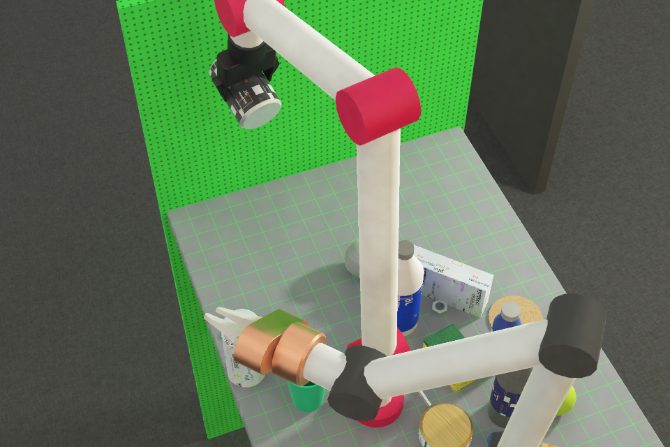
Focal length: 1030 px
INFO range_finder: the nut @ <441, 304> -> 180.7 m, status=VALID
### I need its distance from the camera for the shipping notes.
I think there's been a mix-up: it looks like 180.7 centimetres, not 180.7 m.

